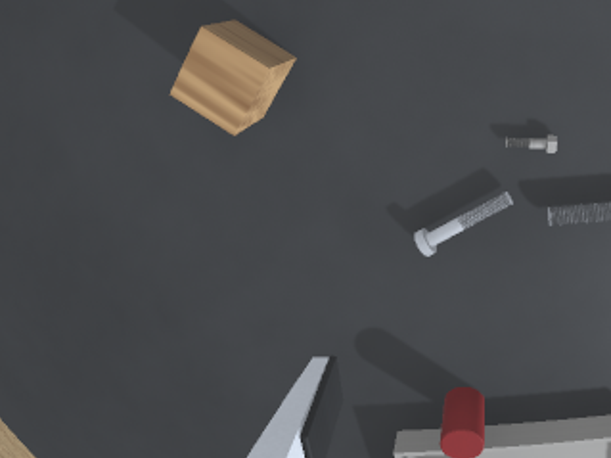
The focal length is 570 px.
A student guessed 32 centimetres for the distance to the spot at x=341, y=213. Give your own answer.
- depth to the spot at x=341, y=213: 25 centimetres.
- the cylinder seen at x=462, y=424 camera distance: 24 centimetres.
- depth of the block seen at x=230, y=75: 20 centimetres.
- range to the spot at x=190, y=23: 23 centimetres.
